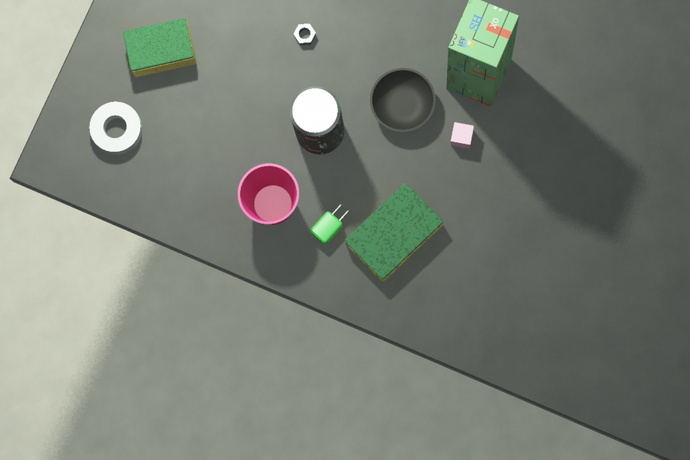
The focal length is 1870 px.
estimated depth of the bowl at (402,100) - 8.3 feet.
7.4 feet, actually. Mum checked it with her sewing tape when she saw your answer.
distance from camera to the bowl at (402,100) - 7.4 feet.
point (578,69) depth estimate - 7.4 feet.
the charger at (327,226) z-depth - 7.3 feet.
